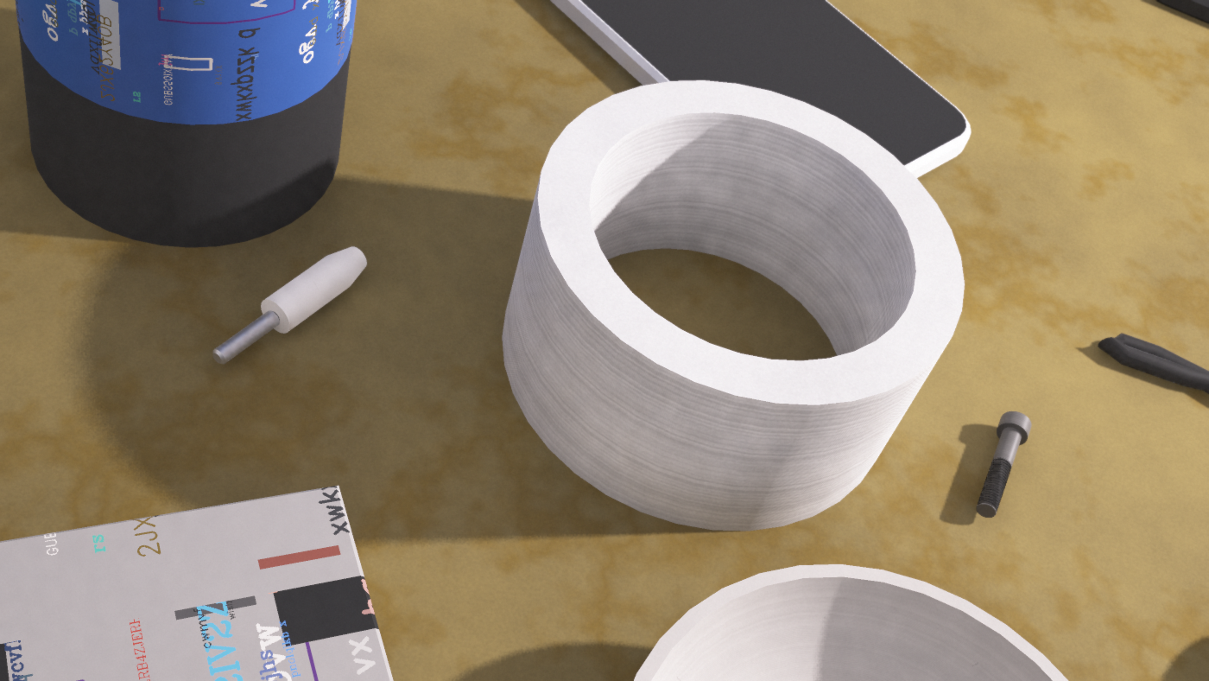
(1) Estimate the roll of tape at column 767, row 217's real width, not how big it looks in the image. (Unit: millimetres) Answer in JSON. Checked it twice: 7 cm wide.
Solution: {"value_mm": 70}
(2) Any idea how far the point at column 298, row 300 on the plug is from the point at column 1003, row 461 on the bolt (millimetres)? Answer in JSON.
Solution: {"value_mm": 131}
